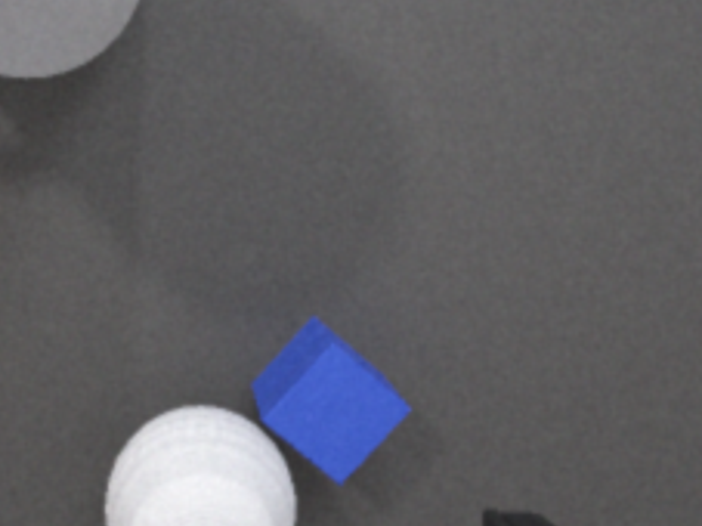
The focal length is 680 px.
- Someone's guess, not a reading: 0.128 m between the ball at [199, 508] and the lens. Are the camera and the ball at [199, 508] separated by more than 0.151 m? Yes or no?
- yes
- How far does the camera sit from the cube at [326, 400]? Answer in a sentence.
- Seen from the camera, the cube at [326, 400] lies at a depth of 0.206 m.
